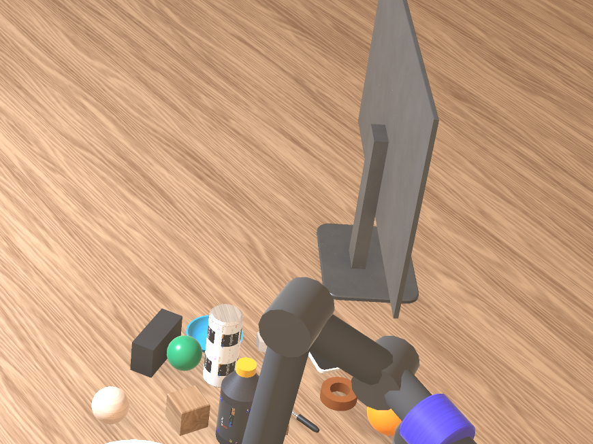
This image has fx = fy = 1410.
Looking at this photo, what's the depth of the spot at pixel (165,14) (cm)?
approx. 325 cm
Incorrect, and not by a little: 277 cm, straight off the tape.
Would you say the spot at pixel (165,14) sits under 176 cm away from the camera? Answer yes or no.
no
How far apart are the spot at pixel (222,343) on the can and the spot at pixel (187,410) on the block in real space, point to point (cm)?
approx. 11 cm
